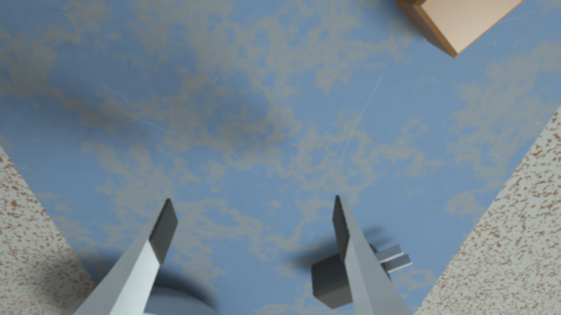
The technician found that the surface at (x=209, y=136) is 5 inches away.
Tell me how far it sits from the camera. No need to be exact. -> 5 inches.
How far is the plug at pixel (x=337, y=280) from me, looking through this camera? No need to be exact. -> ~6 inches.
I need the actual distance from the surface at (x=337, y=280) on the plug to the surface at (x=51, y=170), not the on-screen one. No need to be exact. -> ~6 inches.
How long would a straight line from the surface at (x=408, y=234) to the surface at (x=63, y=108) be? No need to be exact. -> ~7 inches.
